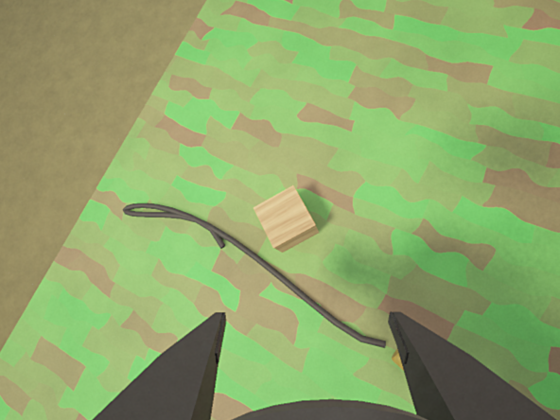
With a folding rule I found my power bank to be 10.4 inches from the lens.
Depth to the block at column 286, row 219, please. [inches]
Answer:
approximately 9.2 inches
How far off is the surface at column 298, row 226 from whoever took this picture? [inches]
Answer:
approximately 9.1 inches
